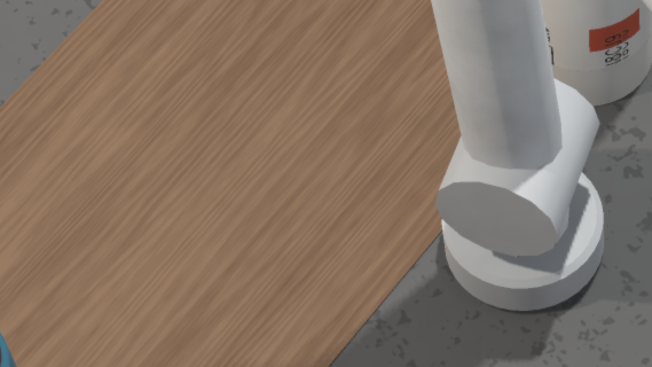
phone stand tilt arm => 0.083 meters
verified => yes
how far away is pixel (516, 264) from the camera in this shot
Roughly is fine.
Estimated at 1.5 meters.
